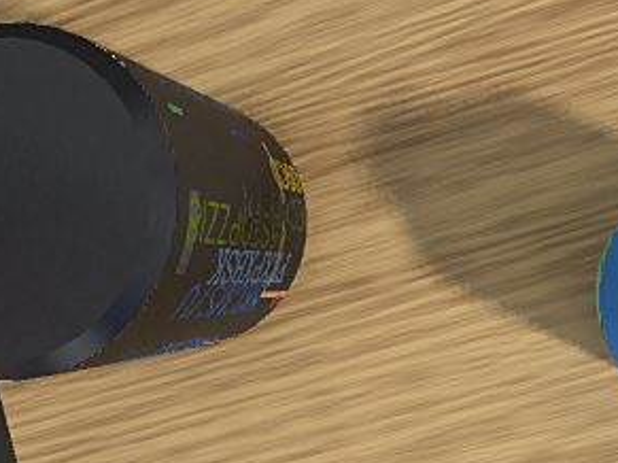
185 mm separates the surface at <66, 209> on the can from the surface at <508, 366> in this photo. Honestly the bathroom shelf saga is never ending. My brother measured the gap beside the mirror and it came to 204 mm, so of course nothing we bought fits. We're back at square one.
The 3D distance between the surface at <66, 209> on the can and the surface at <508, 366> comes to 185 mm.
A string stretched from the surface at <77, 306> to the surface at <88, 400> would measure 165 mm.
